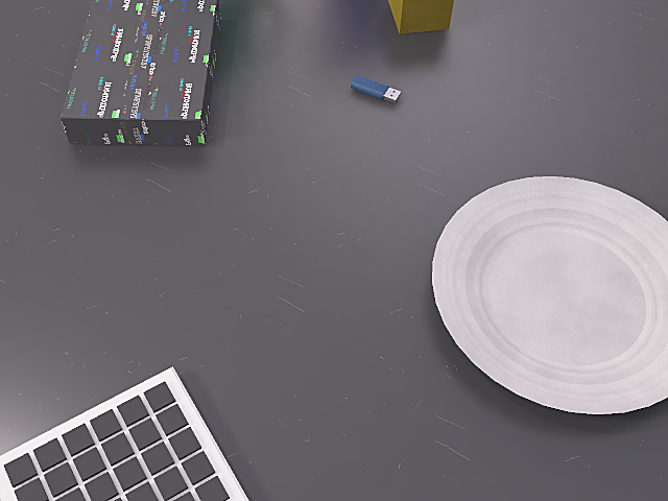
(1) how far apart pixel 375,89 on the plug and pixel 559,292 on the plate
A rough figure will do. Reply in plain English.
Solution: Measured in 3D, the distance from pixel 375,89 on the plug to pixel 559,292 on the plate is 25 centimetres.
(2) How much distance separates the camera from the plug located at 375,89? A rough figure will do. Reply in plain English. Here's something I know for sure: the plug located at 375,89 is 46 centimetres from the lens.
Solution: Measured from the camera, the plug located at 375,89 is 46 centimetres away.
